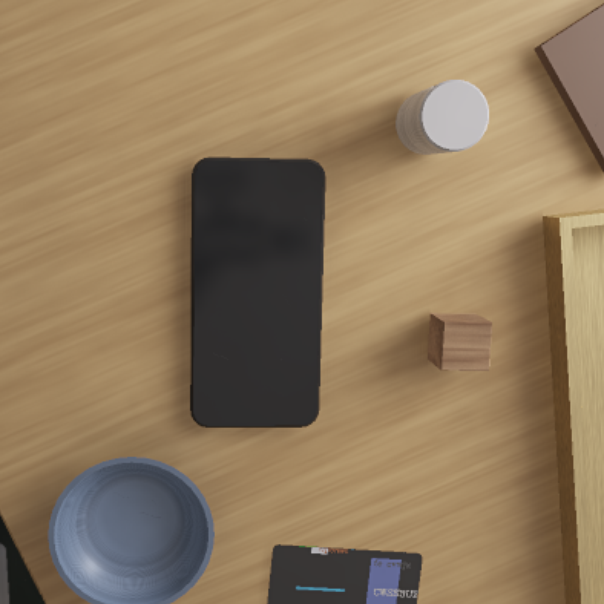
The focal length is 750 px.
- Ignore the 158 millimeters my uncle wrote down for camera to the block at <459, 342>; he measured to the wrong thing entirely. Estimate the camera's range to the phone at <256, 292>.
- 393 millimeters
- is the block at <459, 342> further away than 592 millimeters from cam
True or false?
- false
